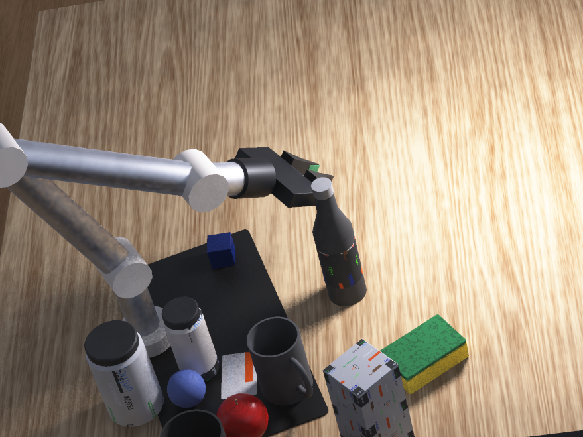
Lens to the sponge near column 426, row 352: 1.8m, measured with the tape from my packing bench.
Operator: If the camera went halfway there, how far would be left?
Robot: 0.9m
